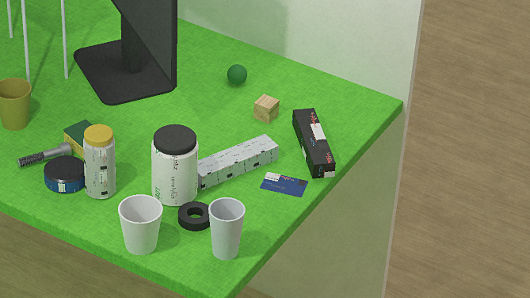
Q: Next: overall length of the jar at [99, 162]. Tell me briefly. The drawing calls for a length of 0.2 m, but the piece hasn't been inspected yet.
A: It comes to about 0.15 m.
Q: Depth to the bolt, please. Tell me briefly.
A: Roughly 2.86 m from the viewpoint.
